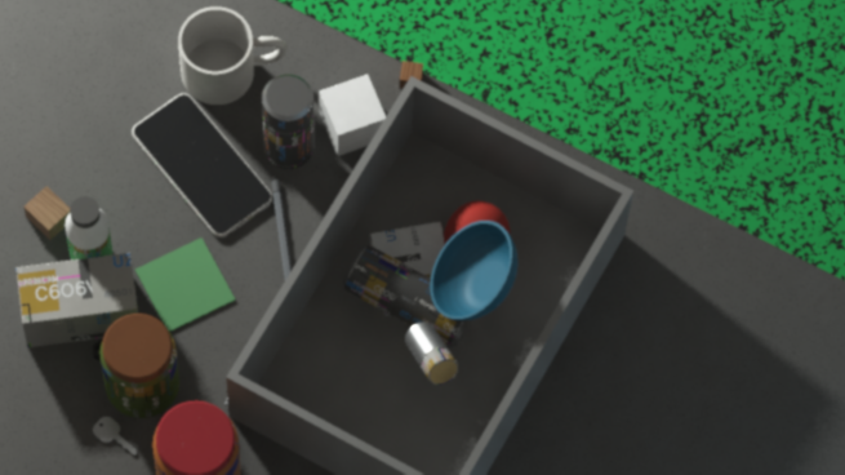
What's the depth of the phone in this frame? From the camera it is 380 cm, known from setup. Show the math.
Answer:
Depth: about 380.0 cm (from the question)
There's nothing to calculate: the depth is 380.0 cm.
